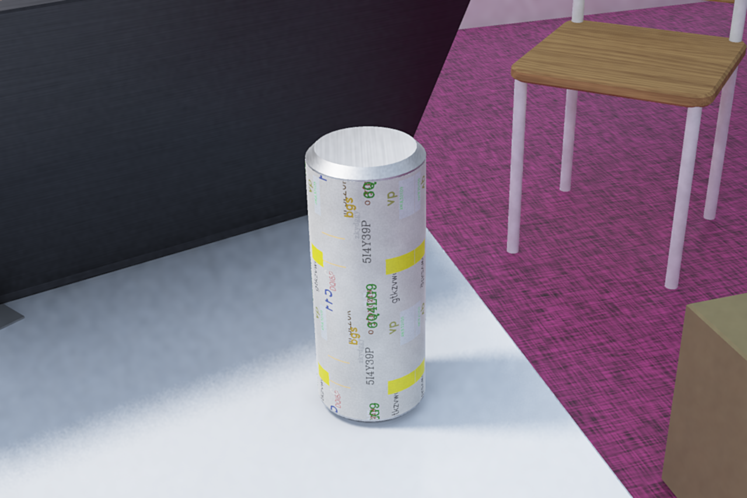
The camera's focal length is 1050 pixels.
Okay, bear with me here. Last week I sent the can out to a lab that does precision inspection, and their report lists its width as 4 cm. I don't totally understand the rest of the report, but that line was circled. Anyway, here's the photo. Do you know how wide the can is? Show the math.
Physical span = 4.0 cm (from the question)
Answer: 4.0 cm
